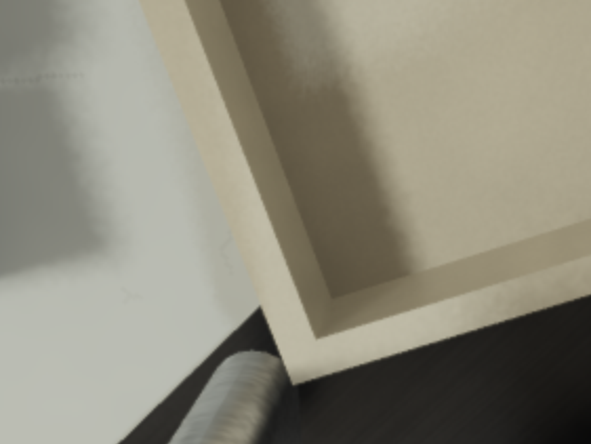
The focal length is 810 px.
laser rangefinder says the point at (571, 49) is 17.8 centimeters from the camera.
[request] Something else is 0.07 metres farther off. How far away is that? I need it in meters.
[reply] 0.248 metres.
